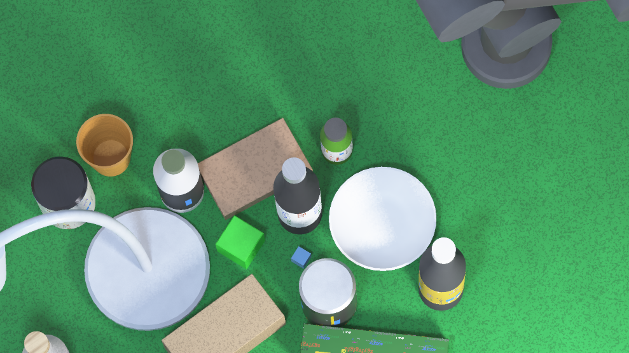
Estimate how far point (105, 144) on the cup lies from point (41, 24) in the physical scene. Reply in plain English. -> My estimate is 0.6 feet.
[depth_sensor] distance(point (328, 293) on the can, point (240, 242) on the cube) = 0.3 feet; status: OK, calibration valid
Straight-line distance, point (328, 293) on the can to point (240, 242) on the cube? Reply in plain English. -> It comes to 0.3 feet.
